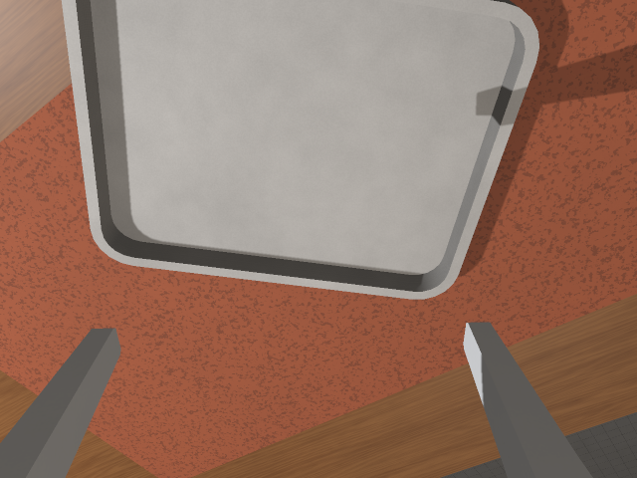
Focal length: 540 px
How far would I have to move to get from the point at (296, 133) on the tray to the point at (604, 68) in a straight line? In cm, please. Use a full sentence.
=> As the crow flies, the point at (296, 133) on the tray to the point at (604, 68) is 16 cm.
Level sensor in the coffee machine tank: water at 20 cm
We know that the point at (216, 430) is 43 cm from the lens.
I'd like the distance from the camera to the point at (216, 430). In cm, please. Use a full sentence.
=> The camera is separated from the point at (216, 430) by 43 cm.
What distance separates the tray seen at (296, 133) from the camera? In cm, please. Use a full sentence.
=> The camera depth at the tray seen at (296, 133) is 28 cm.
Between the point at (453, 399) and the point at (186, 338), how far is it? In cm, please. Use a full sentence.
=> Measured point to point, the point at (186, 338) and the point at (453, 399) are 20 cm apart.
